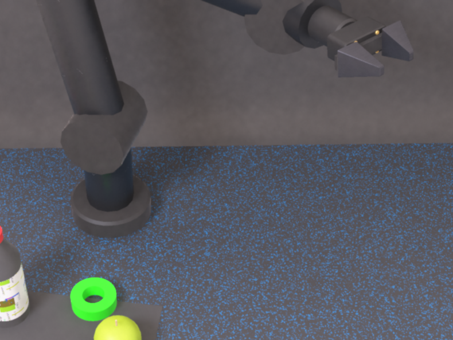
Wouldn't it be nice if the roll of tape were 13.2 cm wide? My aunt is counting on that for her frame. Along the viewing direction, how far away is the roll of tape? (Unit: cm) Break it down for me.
Actual size ≈ 6.3 cm
Endpoints: (71, 302), (116, 296)
Size in pixels = √((116 - 71)² + (302 - 296)²) = 45 px
Focal length ≈ 870 px
Depth = focal length × actual size / size in pixels = 870 × 6.3 / 45 = 121.8 cm
